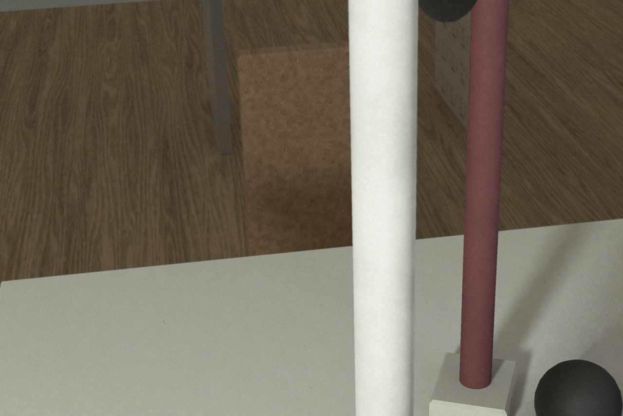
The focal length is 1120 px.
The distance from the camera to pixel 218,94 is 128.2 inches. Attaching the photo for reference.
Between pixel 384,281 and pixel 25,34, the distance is 168.9 inches.
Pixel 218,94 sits 128.2 inches from the camera.
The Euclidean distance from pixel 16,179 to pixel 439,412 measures 104.2 inches.
